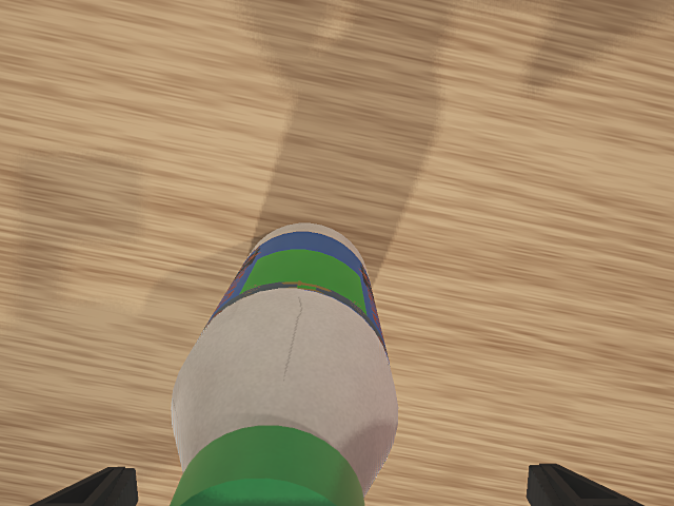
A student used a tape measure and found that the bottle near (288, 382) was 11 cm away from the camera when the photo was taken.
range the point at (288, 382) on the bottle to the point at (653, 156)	19 cm.
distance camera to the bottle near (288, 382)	11 cm.
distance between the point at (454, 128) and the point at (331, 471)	17 cm.
